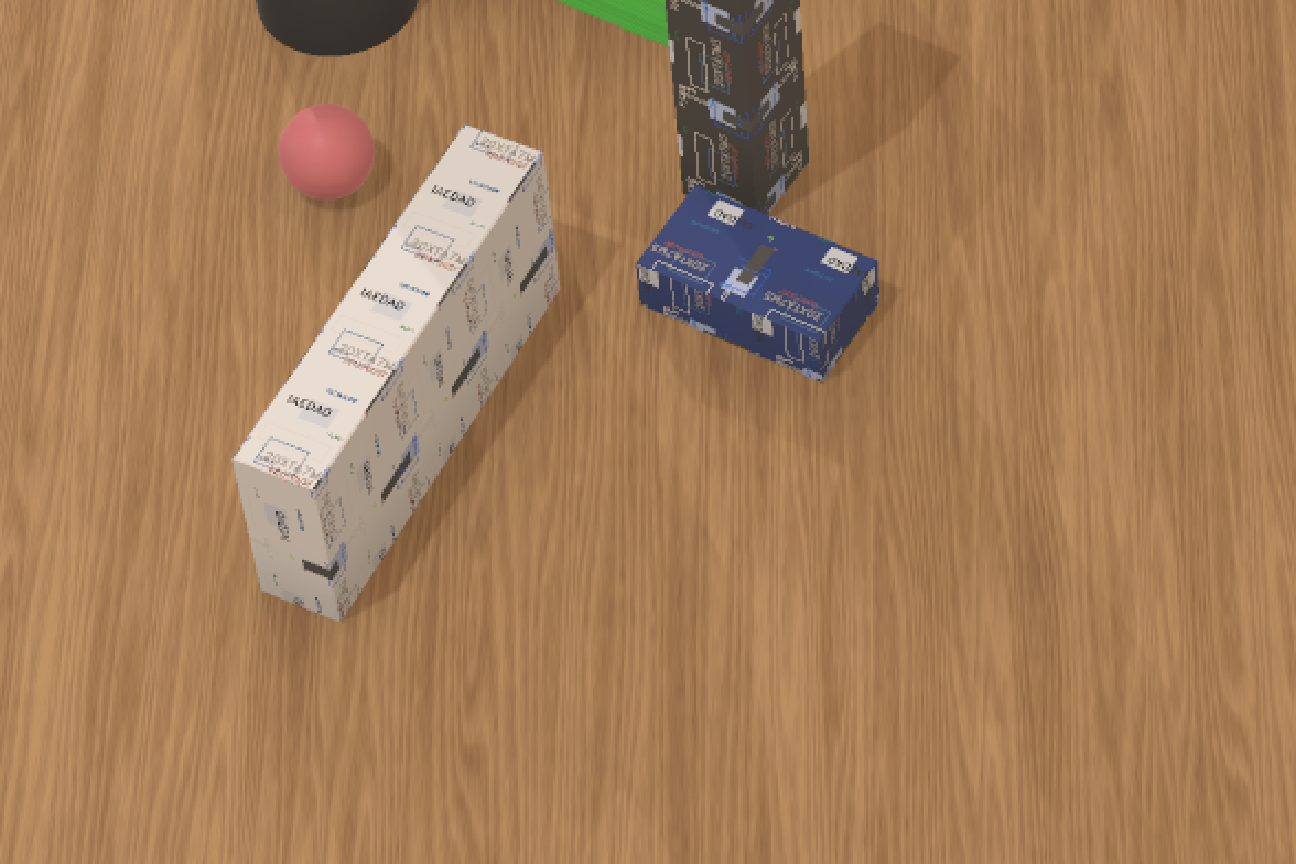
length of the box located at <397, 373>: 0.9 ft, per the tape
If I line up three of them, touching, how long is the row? 2.7 ft
